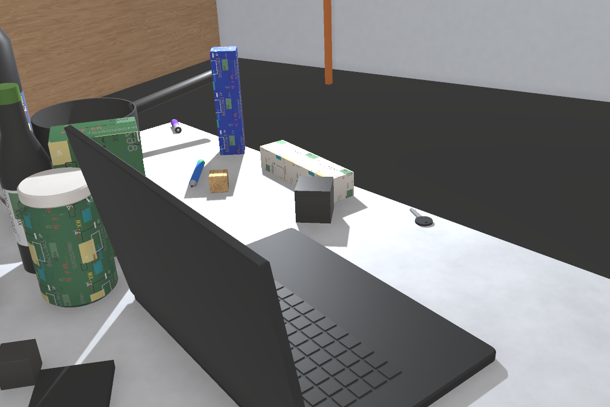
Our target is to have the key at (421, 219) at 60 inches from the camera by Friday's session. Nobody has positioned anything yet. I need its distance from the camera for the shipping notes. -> 34.9 inches
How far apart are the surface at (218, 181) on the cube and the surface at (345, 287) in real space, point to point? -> 13.6 inches
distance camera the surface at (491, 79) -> 160 inches
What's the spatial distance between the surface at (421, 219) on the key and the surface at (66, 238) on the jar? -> 18.4 inches
